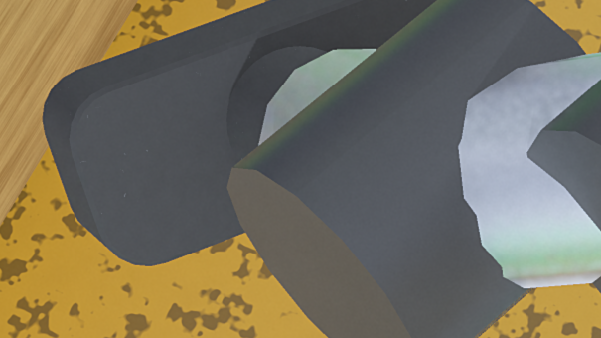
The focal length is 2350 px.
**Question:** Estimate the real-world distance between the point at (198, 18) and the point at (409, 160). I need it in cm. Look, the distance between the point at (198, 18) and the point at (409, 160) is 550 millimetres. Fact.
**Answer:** 55 centimeters.

